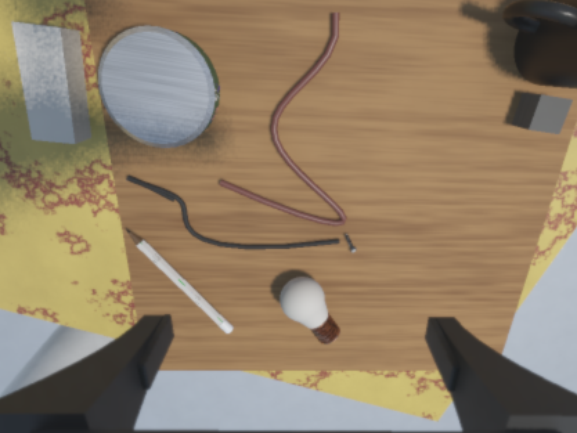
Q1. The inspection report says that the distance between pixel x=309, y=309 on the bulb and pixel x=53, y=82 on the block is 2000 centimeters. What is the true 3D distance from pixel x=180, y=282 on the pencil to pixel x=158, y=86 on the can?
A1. 18 centimeters

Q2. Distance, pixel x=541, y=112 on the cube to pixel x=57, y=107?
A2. 38 centimeters

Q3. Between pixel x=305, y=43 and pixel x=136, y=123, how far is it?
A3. 15 centimeters

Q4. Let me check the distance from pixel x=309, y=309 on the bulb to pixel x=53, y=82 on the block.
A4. 2000 centimeters can't be right. It looks like about 27 centimeters.

